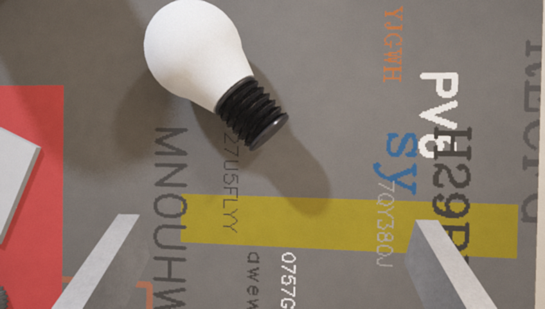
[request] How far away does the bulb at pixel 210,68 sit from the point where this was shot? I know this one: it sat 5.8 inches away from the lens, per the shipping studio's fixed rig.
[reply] 5.8 inches.
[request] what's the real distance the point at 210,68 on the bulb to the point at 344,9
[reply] Approximately 3.5 inches.
